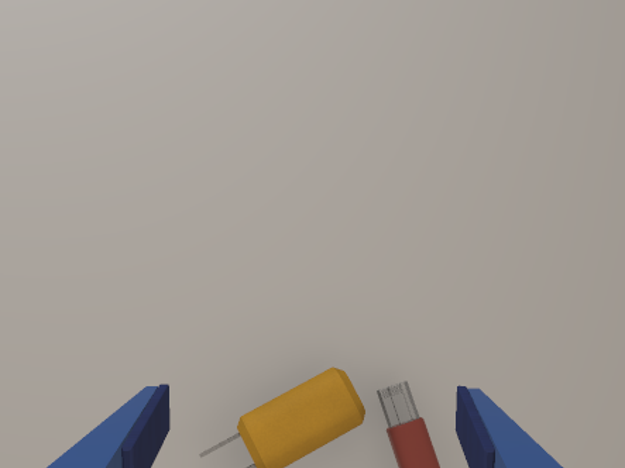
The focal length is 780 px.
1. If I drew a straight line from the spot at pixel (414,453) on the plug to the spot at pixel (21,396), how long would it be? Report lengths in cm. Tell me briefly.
approx 15 centimeters
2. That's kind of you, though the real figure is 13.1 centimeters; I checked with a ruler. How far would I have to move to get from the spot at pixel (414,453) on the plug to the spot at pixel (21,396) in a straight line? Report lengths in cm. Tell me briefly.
You said it's 13.1 centimeters.
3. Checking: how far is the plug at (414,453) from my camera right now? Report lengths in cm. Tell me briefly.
Depth: 25.6 centimeters.
